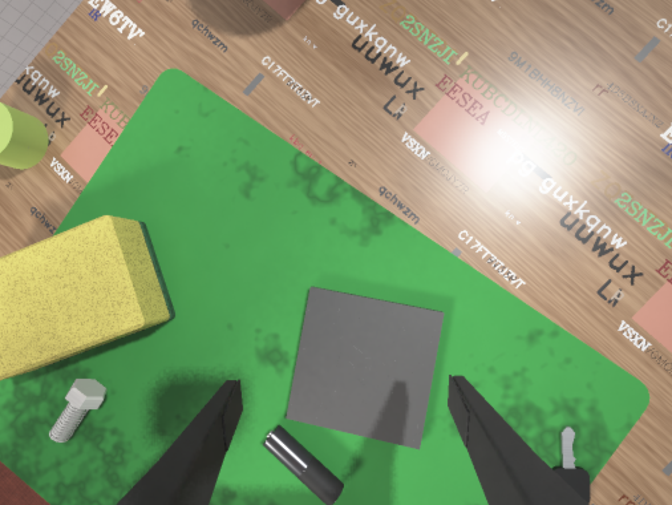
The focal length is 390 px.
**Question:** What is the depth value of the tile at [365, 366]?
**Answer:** The camera is separated from the tile at [365, 366] by 223 mm.

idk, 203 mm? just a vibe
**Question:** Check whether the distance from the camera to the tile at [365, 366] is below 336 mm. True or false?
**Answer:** true

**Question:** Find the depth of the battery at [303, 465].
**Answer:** The battery at [303, 465] sits 218 mm from the camera.

